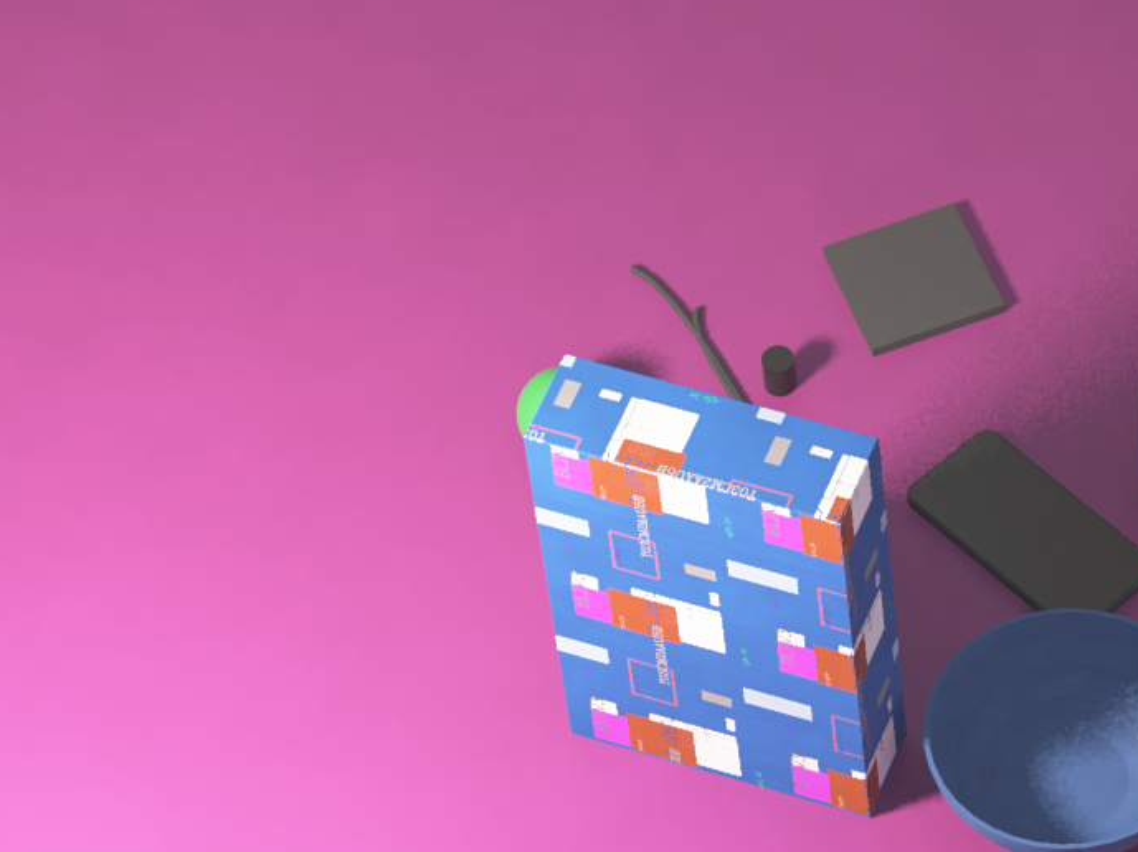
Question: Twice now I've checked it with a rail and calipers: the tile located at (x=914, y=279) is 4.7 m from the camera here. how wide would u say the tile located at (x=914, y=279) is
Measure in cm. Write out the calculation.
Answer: Depth ≈ 470.0 cm (from the question)
Opposite edges: (848, 302), (981, 256)
Apparent size = √((981 − 848)² + (302 − 256)²) = 141 px
Focal length ≈ 6830 px
Physical size = depth × apparent size / focal length = 470.0 × 141 / 6830 = 9.7 cm
